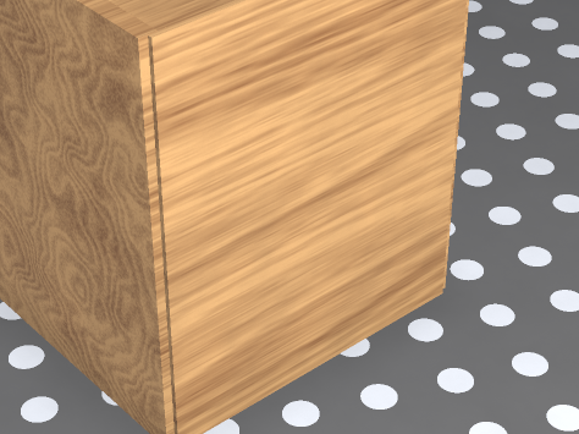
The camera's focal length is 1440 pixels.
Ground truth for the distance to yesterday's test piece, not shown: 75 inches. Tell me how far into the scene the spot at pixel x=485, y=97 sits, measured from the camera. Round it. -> 50 inches
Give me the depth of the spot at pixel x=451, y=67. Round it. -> 37 inches
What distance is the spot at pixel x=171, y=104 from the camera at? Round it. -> 31 inches
